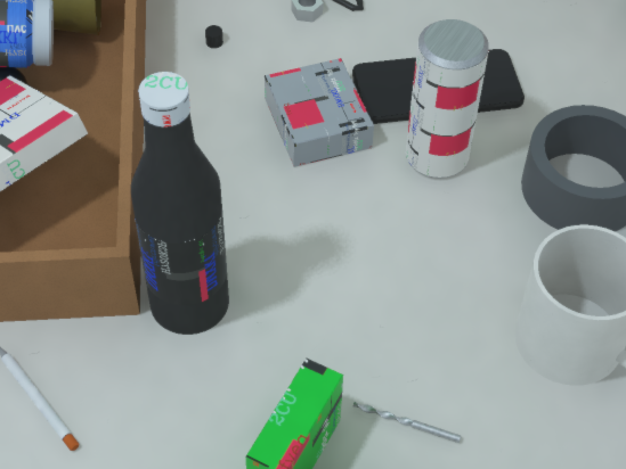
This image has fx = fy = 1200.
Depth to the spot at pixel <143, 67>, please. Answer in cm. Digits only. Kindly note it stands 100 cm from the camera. 100
